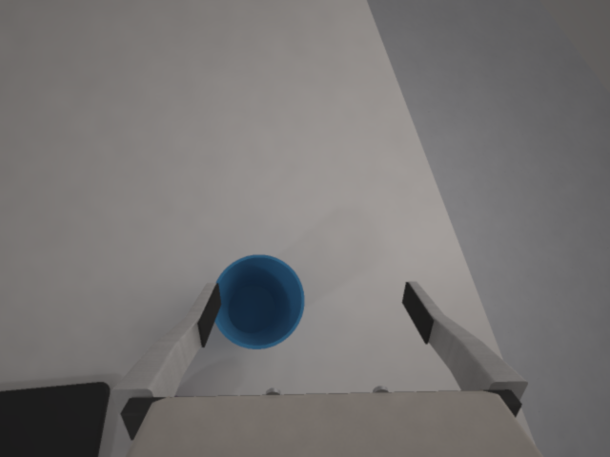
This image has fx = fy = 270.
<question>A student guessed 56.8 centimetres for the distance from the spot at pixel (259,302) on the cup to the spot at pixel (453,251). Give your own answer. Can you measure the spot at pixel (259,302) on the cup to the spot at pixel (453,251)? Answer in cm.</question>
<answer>32.1</answer>
